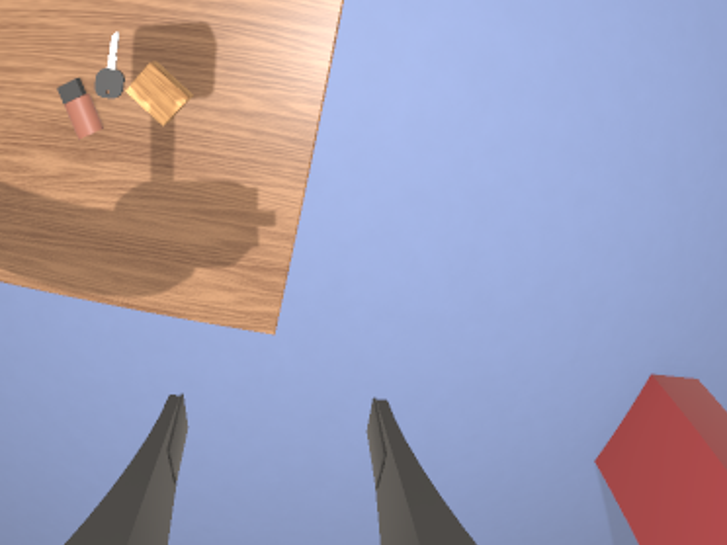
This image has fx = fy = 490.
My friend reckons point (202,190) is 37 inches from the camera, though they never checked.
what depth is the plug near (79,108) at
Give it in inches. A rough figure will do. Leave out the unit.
12

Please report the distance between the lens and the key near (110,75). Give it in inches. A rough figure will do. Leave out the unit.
13

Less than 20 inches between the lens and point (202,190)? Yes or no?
Yes

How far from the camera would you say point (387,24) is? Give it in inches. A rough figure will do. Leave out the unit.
35

